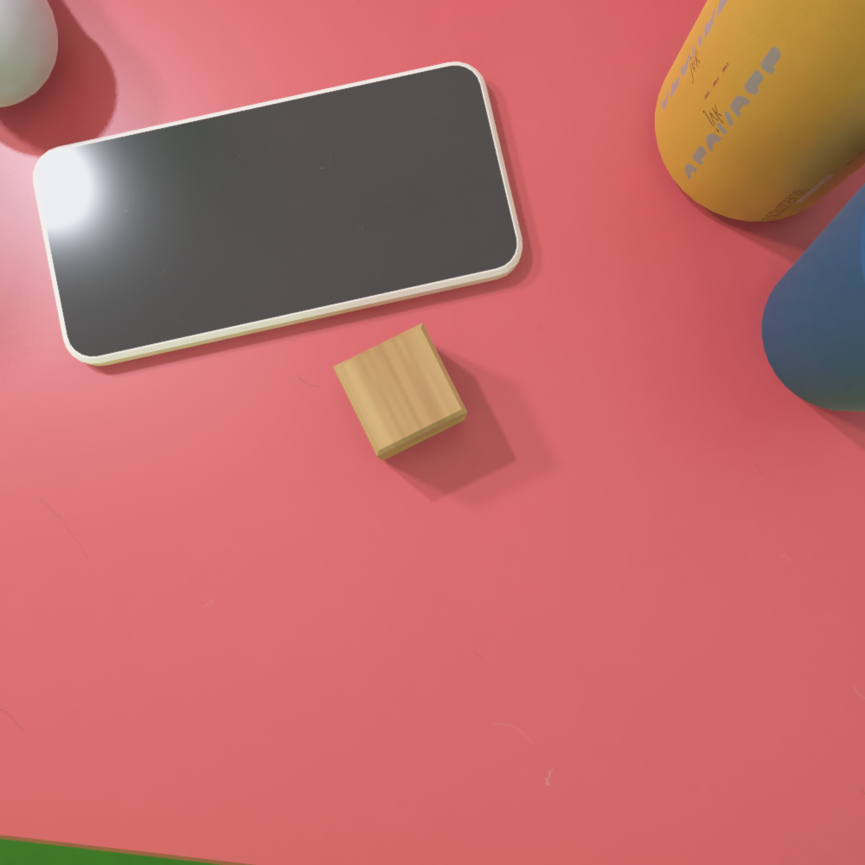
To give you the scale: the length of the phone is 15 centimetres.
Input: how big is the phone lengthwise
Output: 15 centimetres.
